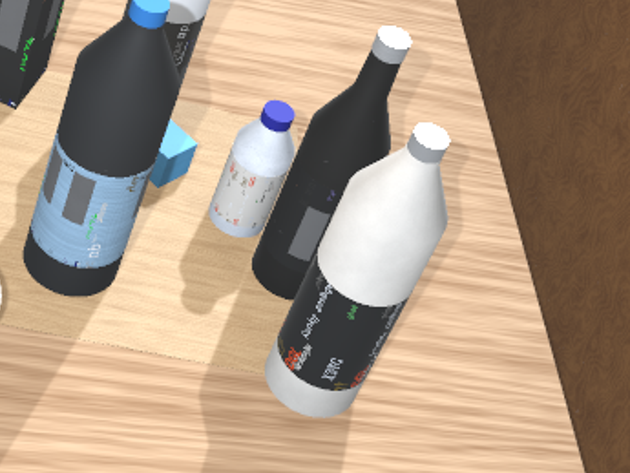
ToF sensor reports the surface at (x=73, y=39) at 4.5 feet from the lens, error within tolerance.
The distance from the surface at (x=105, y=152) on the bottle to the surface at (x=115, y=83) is 0.2 feet.
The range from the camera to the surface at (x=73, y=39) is 4.5 feet.
